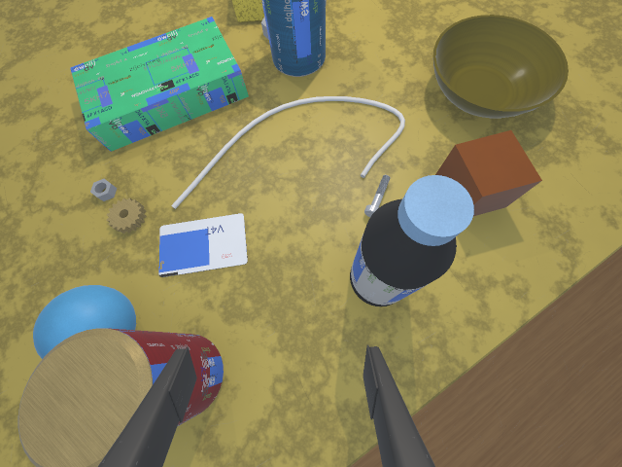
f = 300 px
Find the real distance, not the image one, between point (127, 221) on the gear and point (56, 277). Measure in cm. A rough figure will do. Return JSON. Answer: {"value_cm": 9}
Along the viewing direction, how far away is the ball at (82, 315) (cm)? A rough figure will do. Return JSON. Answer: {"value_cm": 22}
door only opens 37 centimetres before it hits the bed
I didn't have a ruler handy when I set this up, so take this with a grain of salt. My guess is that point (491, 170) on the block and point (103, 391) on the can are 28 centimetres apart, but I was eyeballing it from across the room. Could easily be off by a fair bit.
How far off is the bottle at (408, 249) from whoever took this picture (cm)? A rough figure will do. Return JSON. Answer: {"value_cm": 15}
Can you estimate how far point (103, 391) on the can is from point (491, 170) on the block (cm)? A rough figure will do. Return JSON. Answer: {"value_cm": 30}
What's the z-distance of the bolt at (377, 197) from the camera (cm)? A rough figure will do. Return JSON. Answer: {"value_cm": 30}
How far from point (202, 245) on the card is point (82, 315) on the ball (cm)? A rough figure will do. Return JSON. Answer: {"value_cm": 11}
